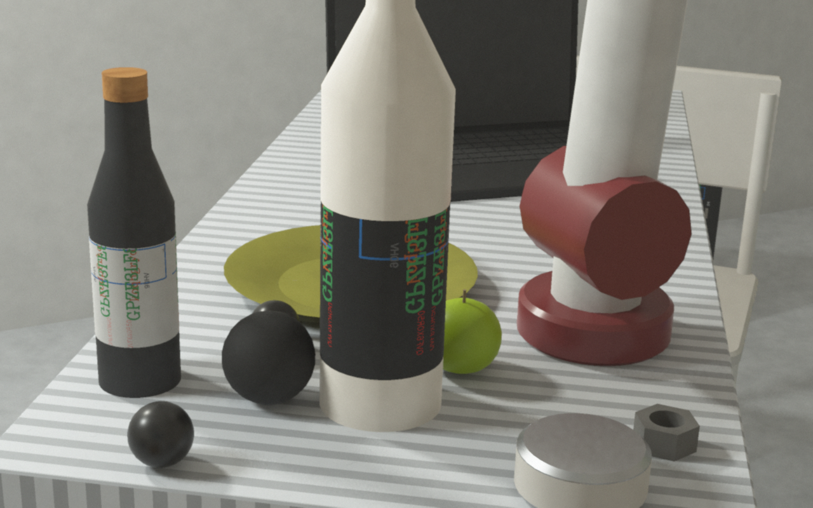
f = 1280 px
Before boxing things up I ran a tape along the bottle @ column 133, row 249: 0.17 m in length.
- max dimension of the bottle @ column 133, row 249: 0.17 m
